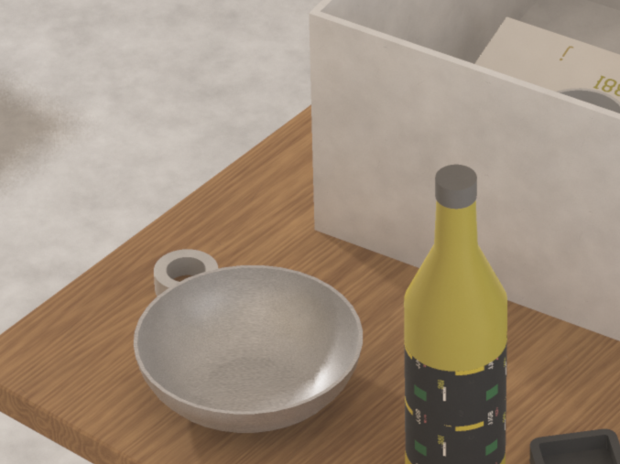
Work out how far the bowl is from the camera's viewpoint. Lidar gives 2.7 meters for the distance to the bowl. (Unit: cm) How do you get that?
Depth = 270.0 cm, as given
Answer: 270.0 cm
